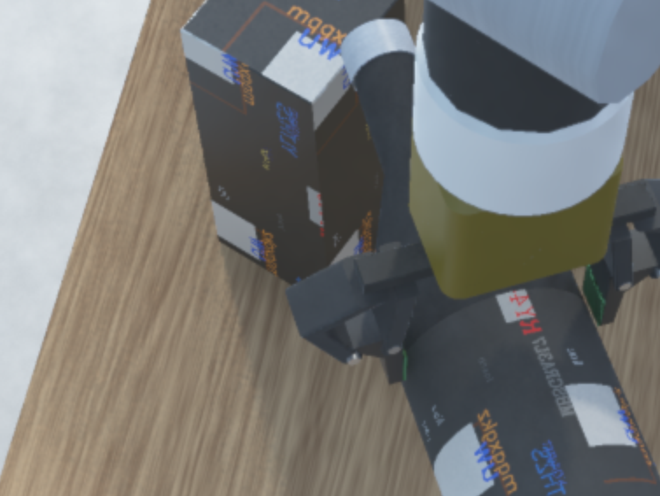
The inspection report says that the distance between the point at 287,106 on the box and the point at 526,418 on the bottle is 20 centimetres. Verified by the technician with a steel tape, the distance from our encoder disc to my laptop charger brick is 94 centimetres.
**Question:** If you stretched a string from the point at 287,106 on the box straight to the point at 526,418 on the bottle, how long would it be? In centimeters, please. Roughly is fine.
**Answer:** 20

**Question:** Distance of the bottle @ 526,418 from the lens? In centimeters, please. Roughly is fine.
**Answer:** 65

